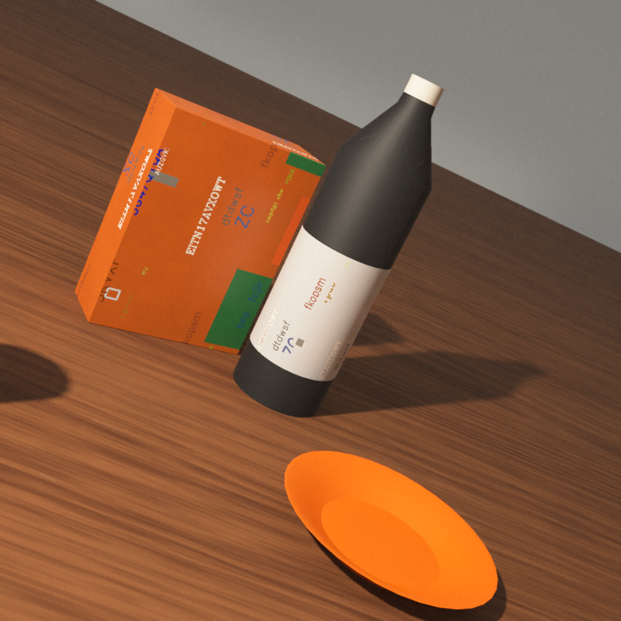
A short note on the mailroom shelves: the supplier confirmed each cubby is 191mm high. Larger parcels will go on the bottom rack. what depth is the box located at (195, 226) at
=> Approx. 733mm.
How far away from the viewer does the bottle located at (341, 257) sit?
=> Approx. 696mm.
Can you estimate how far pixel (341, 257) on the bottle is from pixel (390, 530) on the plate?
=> Approx. 225mm.
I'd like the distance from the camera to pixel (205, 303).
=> Approx. 774mm.
